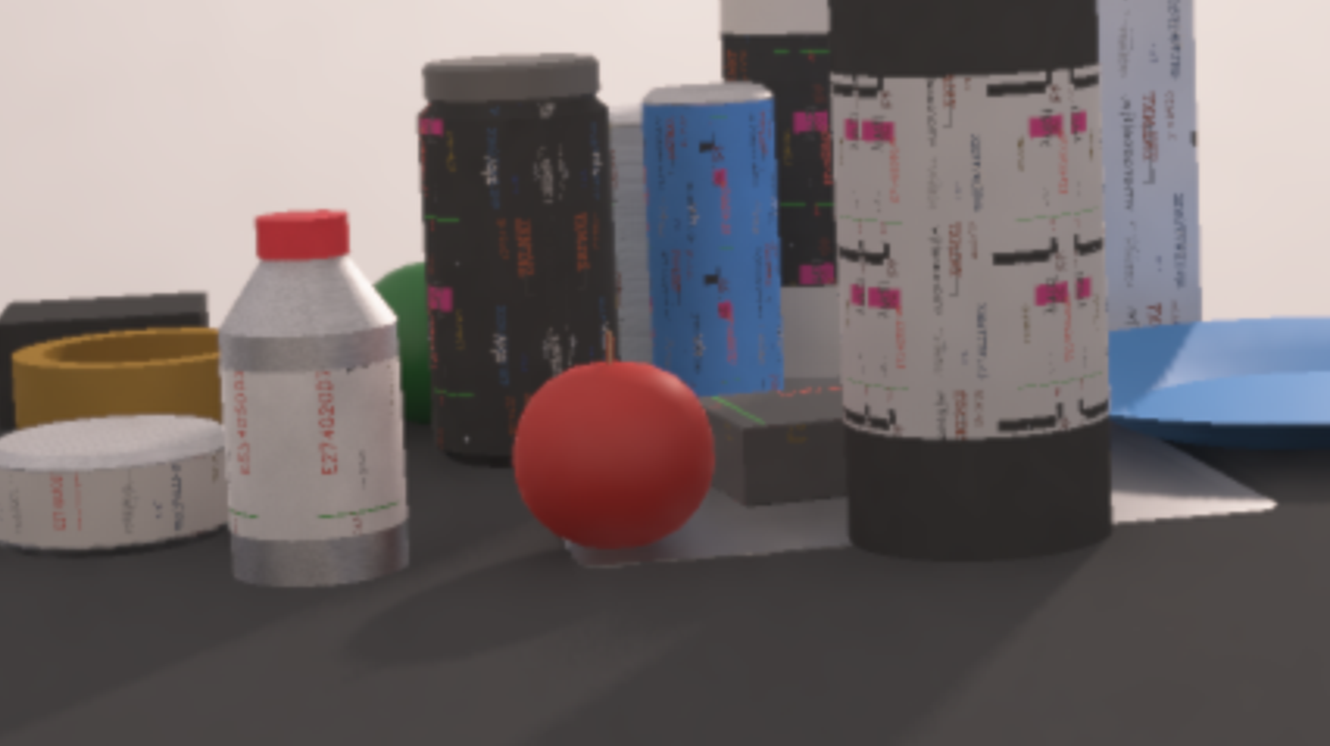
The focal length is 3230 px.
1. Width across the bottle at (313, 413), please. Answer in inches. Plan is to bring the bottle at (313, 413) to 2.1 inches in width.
2.2 inches.
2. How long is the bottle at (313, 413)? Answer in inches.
4.7 inches.
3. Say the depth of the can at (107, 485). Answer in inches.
42.6 inches.
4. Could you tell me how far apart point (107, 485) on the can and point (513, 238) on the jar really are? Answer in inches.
7.5 inches.
